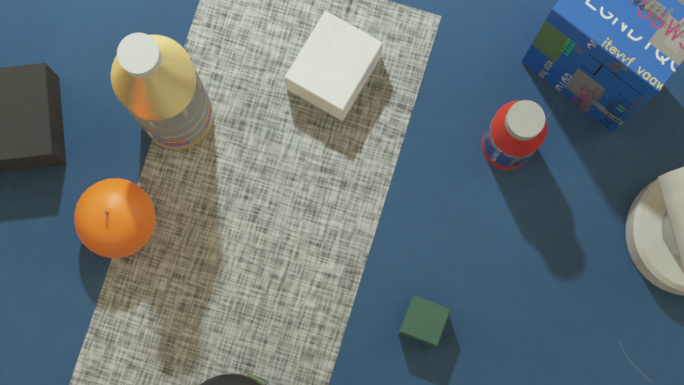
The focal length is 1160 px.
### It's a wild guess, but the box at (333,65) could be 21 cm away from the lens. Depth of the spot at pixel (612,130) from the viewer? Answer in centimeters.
101.7 cm.

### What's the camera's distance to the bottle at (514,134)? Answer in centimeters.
91.5 cm.

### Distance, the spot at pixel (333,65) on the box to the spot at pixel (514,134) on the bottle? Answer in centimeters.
17.2 cm.

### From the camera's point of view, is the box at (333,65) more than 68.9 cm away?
Yes.

